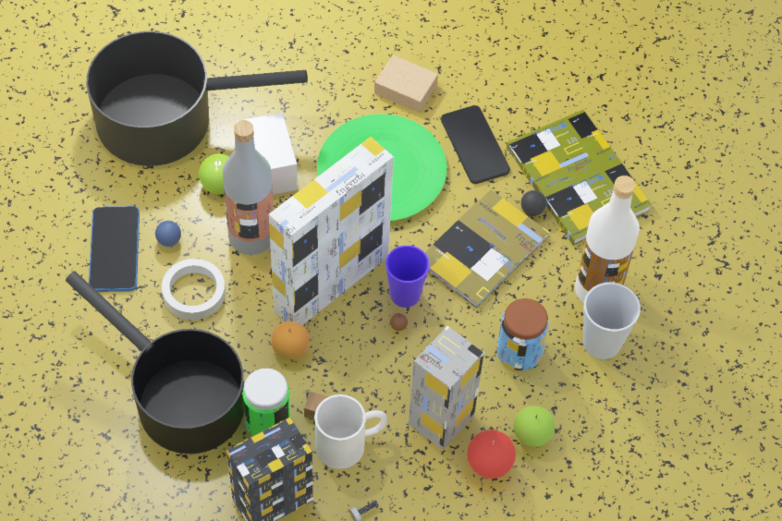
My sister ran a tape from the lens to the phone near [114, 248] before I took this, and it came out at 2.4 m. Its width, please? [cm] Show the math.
Distance ≈ 240.0 cm (given)
Edges: (91, 248), (138, 249)
Span in the image = √((138 − 91)² + (249 − 248)²) = 47 px
Focal length ≈ 1770 px
Physical span = distance × span in the image / focal length = 240.0 × 47 / 1770 = 6.4 cm
